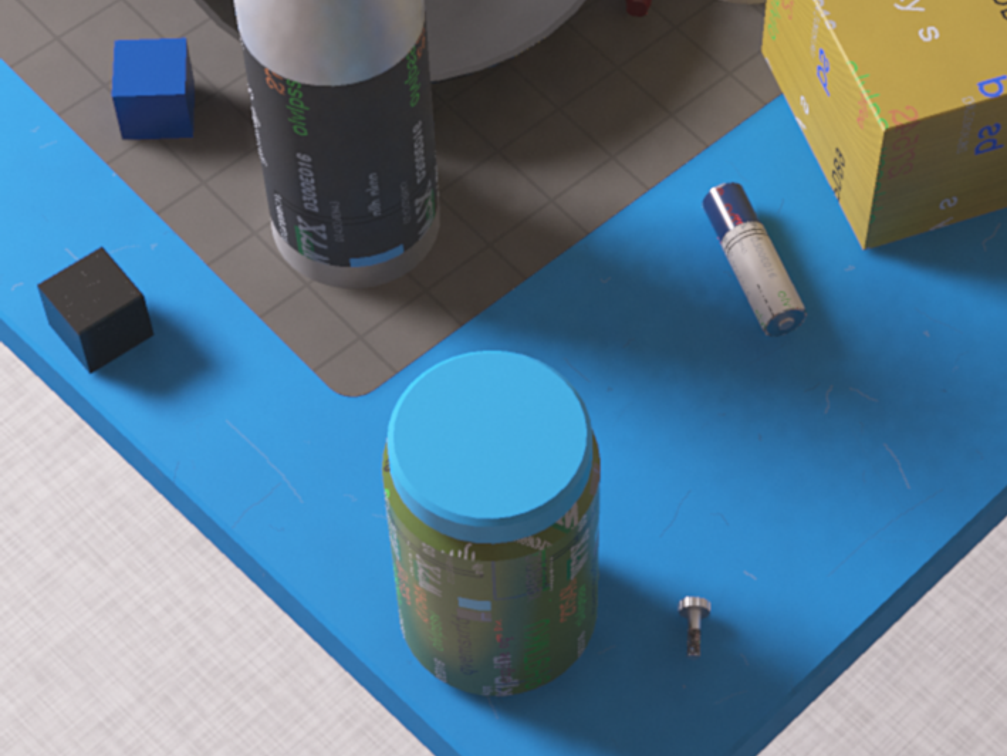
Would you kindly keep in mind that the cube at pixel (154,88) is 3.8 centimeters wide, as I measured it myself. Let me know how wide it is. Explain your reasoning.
True size = 3.8 cm (from the question)
No estimate is needed, so the answer is 3.8 cm.
